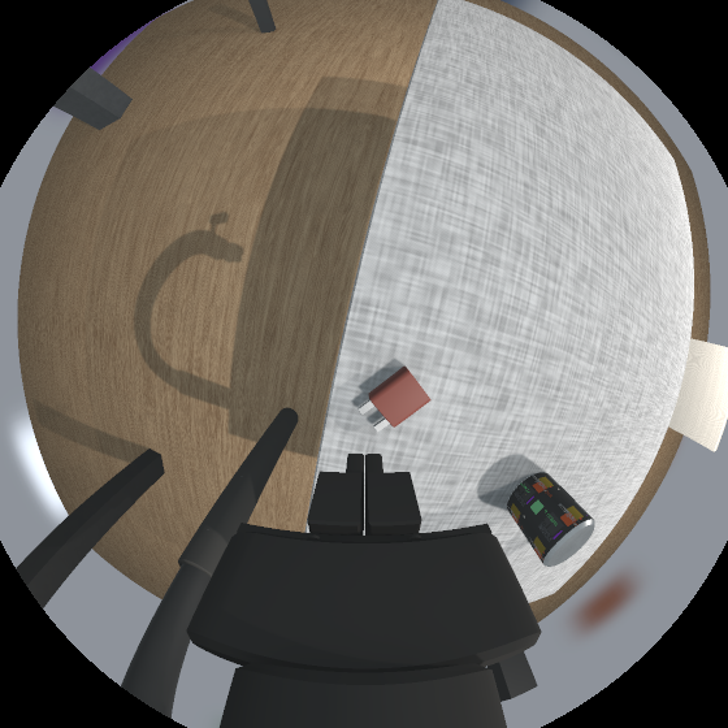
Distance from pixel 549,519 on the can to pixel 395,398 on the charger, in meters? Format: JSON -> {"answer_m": 0.221}
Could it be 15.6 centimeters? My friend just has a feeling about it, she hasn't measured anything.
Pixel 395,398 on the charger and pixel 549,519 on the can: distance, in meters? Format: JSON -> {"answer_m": 0.221}
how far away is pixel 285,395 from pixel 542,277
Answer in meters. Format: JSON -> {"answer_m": 0.983}
